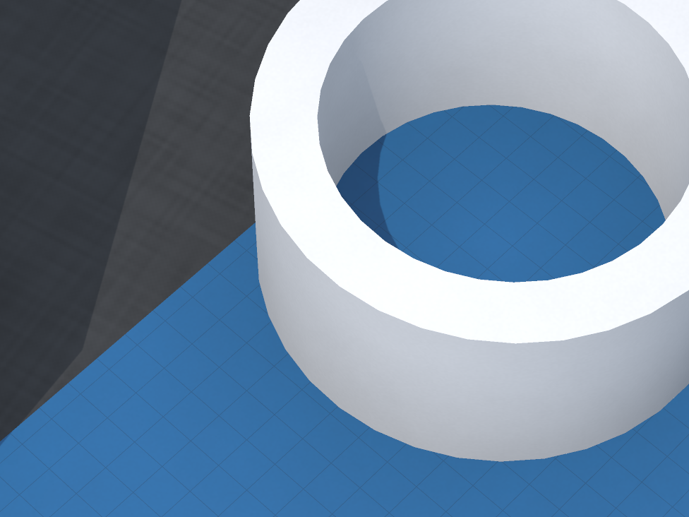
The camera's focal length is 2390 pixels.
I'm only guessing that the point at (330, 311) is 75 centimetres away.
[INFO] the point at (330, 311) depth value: 46.4 centimetres
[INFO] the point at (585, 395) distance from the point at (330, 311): 5.3 centimetres
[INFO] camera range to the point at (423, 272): 45.5 centimetres
